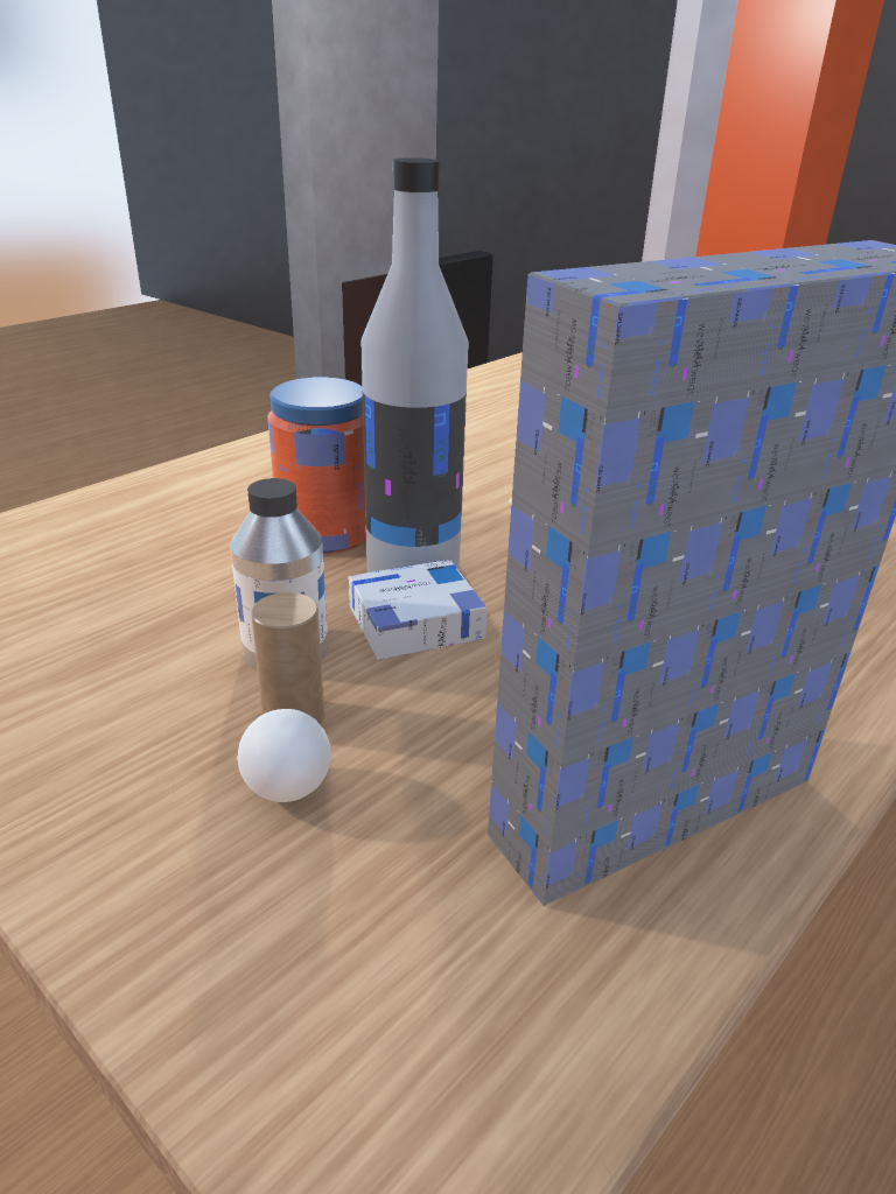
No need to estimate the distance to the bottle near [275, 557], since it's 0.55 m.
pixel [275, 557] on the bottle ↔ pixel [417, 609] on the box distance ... 0.116 m.
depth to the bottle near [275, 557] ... 0.55 m.
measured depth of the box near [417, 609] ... 0.619 m.
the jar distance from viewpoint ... 0.689 m.
